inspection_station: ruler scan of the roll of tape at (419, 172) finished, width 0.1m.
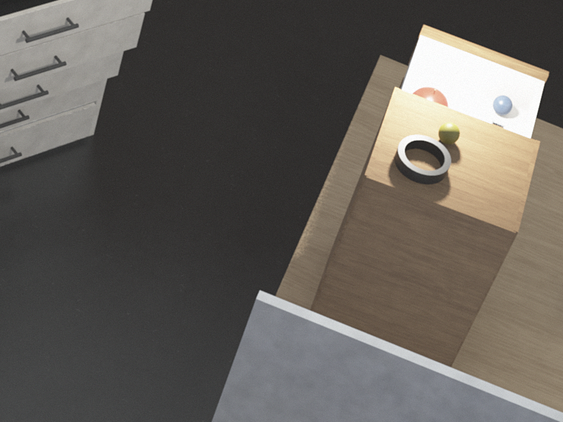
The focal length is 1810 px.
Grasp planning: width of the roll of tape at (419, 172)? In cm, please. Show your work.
Actual span = 10.0 cm (your figure)
There's nothing to calculate: the width is 10.0 cm.
